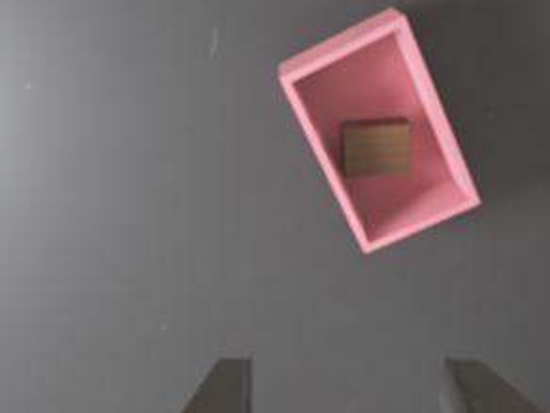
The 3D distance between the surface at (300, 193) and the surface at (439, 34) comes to 98 millimetres.
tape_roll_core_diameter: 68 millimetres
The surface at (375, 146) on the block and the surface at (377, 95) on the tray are 25 millimetres apart.
